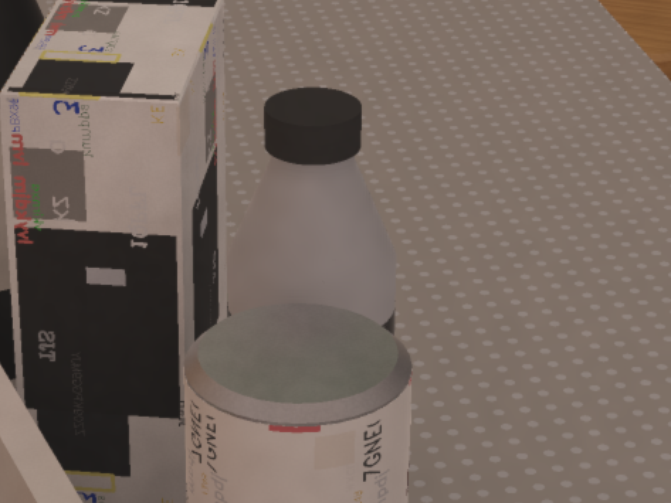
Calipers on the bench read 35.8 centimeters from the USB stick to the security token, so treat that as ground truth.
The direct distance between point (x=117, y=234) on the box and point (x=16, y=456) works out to 9 centimeters.
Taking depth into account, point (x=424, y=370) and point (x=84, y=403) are 16.6 centimeters apart.
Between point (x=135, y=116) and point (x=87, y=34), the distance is 5.9 centimeters.
